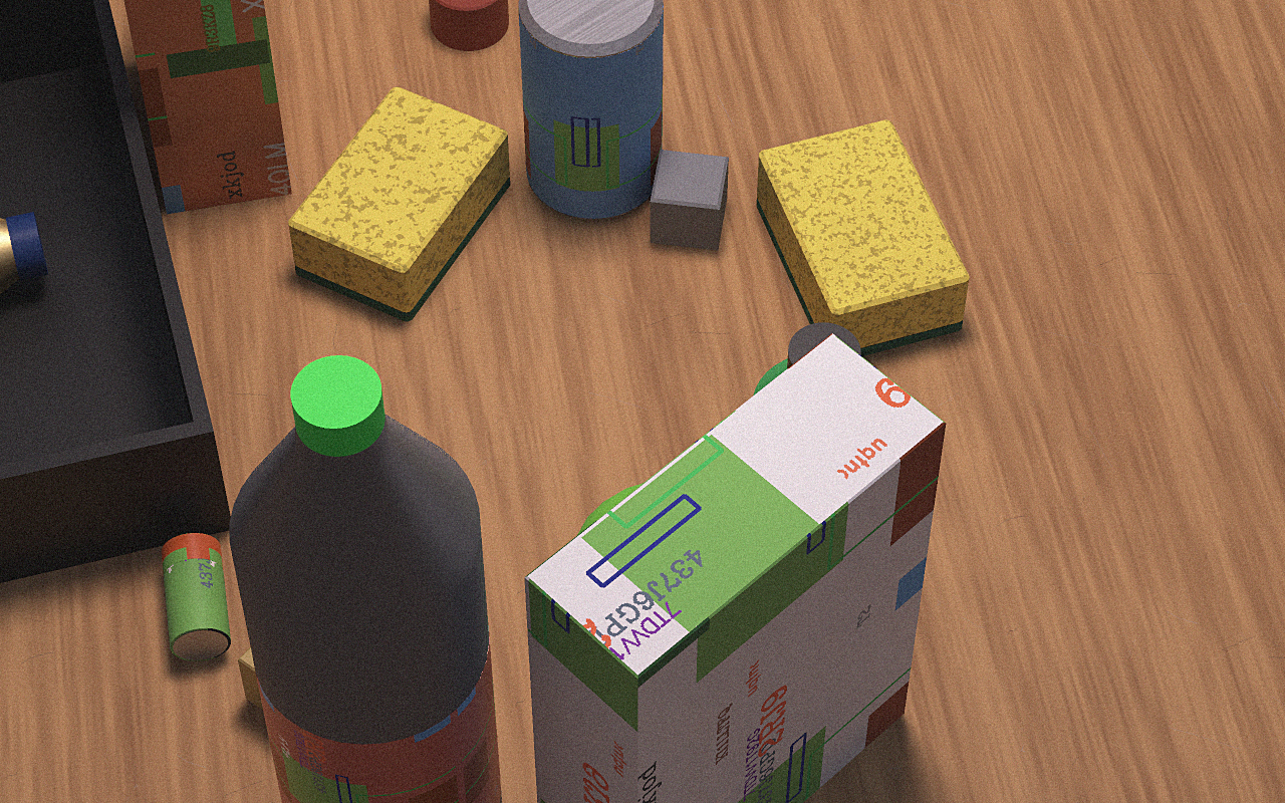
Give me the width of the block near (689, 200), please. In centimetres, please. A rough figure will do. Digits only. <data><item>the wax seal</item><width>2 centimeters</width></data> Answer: 3
